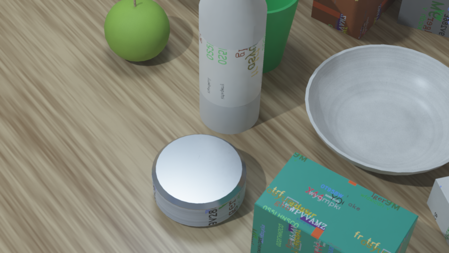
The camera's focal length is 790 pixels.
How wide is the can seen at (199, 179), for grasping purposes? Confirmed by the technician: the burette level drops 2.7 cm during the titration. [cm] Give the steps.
Depth ≈ 70.1 cm
Edges: (152, 180), (245, 180)
Span in pixels = 245 − 152 = 93 px
Actual span = depth × span in pixels / focal length = 70.1 × 93 / 790 = 8.3 cm
